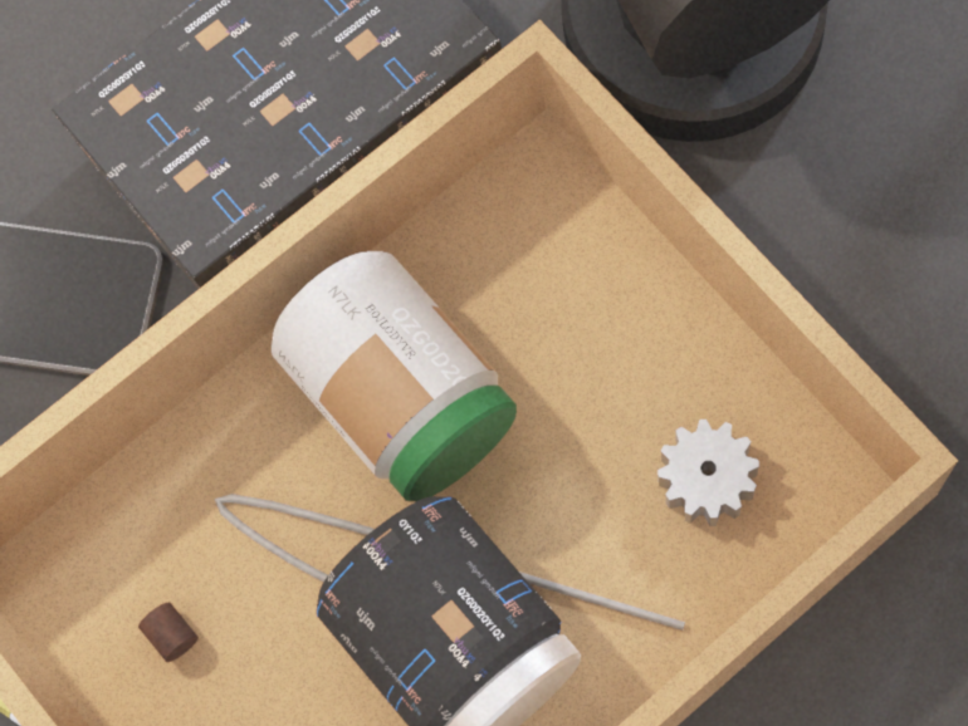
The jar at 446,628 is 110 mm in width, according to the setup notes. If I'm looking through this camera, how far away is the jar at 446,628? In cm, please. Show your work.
Actual size ≈ 11.0 cm (your figure)
Edges: (366, 535), (525, 720)
Size in pixels = √((525 - 366)² + (720 - 535)²) = 244 px
Focal length ≈ 1960 px
Distance = focal length × actual size / size in pixels = 1960 × 11.0 / 244 = 88.4 cm
